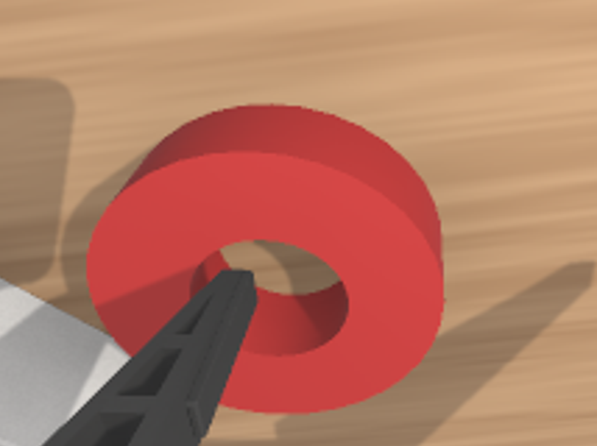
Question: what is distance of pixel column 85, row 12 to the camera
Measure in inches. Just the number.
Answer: 4.8

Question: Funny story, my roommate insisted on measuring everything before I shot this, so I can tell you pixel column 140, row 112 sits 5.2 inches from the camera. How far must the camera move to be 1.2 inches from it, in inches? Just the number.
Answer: 4

